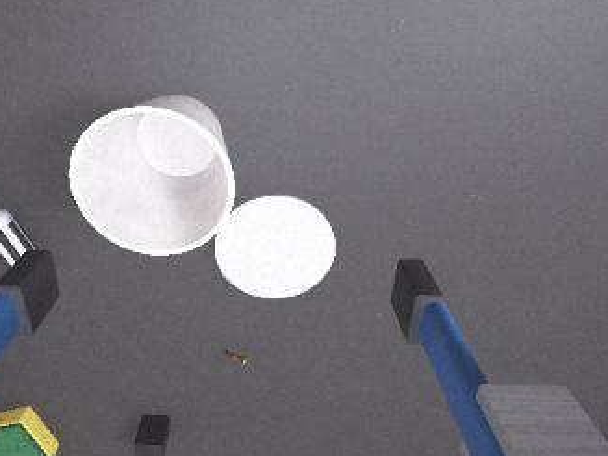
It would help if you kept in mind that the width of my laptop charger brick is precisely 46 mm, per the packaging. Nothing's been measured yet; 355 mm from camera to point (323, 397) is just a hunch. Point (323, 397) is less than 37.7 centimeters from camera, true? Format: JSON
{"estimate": false}

